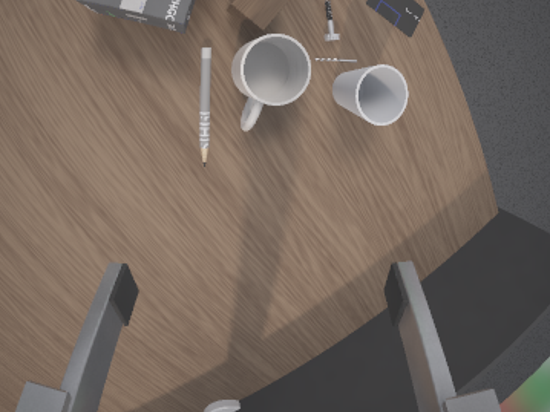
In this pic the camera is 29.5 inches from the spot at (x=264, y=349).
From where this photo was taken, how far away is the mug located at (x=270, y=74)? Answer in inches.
21 inches

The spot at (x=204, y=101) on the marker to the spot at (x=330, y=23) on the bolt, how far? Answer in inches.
9.4 inches

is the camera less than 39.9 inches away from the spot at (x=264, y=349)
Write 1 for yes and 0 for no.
1

